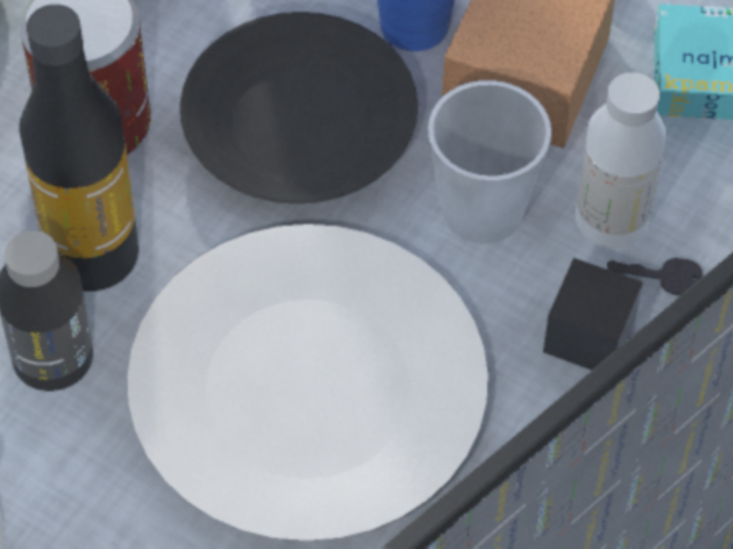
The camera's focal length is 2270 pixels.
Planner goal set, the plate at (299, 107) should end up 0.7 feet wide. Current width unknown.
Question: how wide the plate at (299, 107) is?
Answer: 0.5 feet

